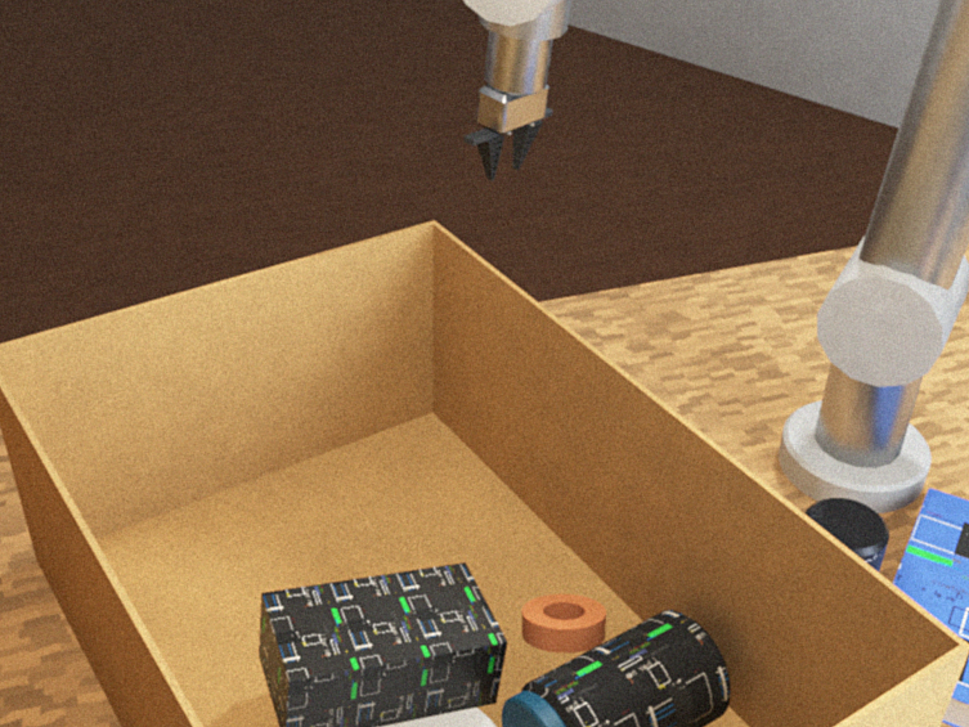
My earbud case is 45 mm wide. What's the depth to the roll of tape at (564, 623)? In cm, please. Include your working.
Real span ≈ 6.1 cm
Edges: (523, 624), (605, 624)
Span in the image = 605 − 523 = 82 px
Focal length ≈ 1190 px
Depth = focal length × real span / span in the image = 1190 × 6.1 / 82 = 88.5 cm
